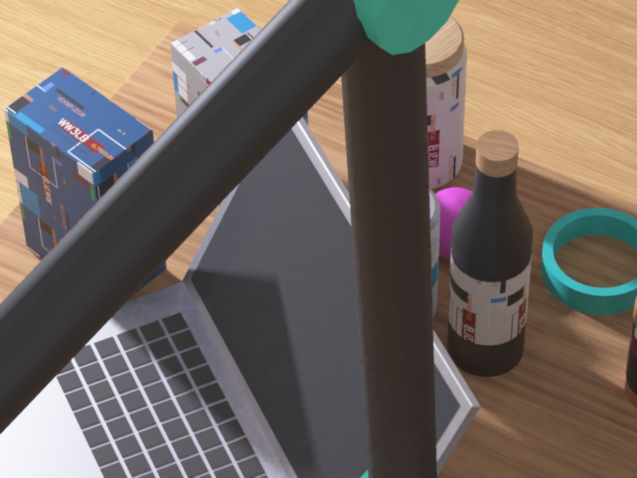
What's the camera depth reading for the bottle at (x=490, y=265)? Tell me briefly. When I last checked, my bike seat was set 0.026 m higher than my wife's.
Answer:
The depth of the bottle at (x=490, y=265) is 1.75 m.
